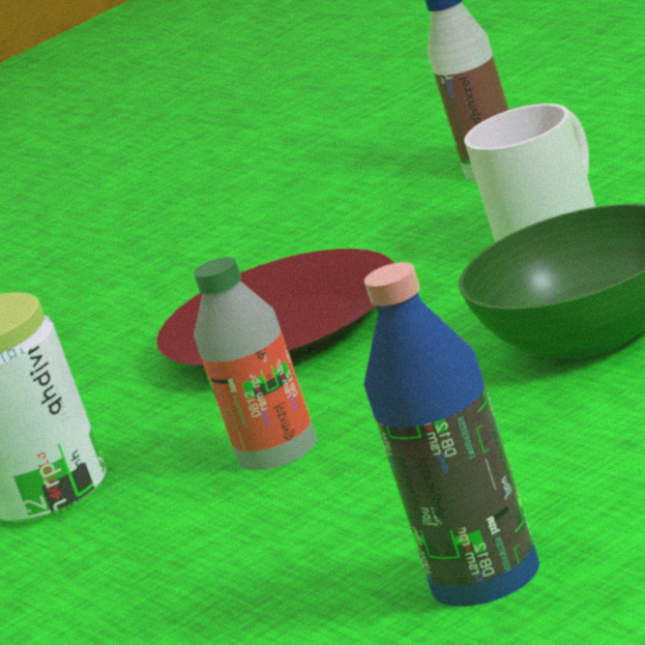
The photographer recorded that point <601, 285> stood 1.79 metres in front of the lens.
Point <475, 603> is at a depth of 1.5 metres.
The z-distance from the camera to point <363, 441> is 1.72 metres.
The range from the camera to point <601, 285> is 1.79 metres.
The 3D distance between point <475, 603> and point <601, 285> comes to 0.34 metres.
